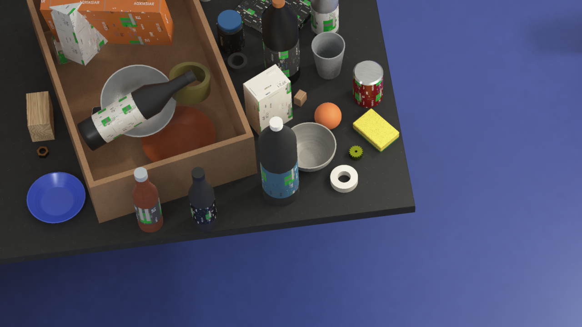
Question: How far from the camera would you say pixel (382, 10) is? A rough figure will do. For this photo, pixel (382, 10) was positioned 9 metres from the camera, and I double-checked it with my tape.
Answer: No need to estimate: it's 9 metres.

